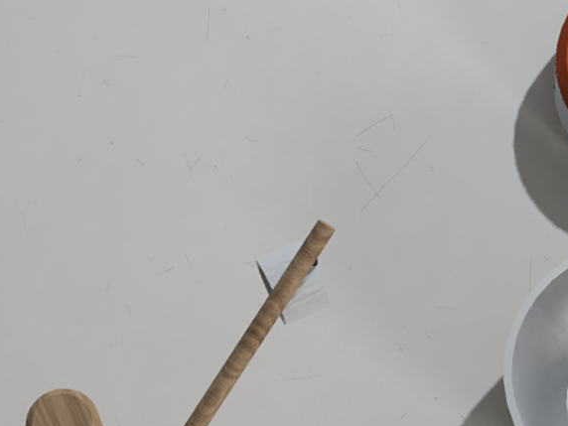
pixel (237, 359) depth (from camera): 123 centimeters
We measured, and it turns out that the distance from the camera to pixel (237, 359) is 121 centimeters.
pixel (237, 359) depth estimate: 121 centimeters
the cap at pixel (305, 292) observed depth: 122 centimeters
